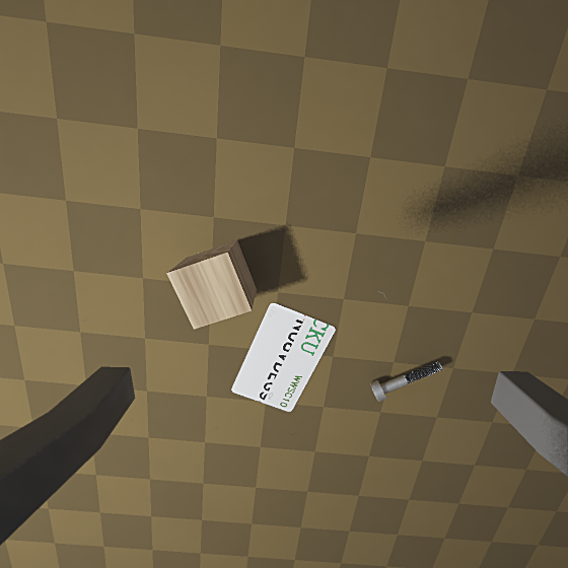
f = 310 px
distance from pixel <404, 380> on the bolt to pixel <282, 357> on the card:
10cm
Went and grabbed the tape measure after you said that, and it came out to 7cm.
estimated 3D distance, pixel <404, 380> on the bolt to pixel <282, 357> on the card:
7cm
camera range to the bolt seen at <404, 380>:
17cm
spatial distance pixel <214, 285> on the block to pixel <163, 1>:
12cm
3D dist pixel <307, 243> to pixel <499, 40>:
12cm
